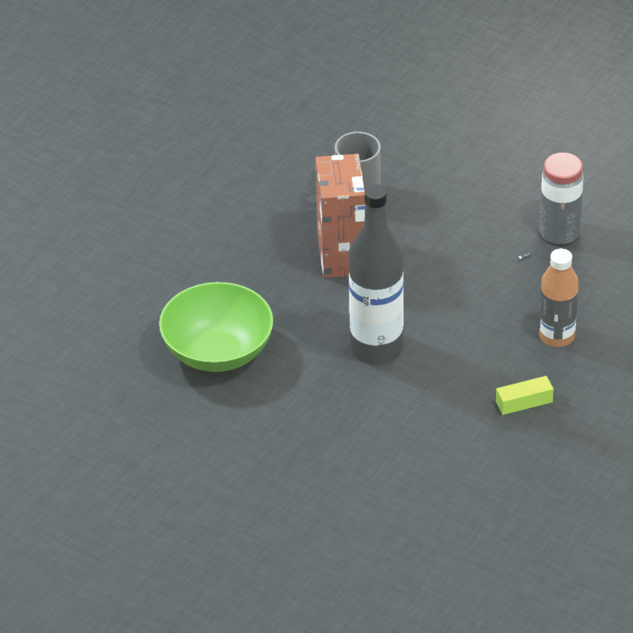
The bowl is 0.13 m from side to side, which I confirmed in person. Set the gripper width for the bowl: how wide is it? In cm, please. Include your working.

True size = 13.0 cm (from the question)
So the width is 13.0 cm.
